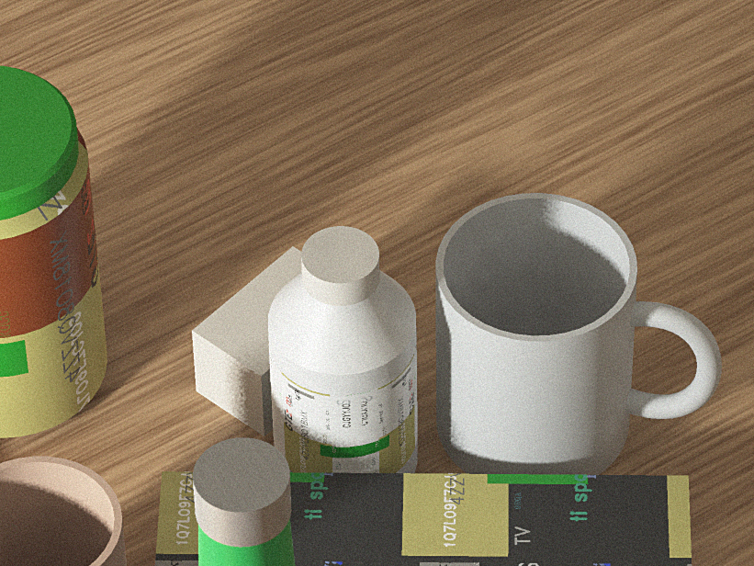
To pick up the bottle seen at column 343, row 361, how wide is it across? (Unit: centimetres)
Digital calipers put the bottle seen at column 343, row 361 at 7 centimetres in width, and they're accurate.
7
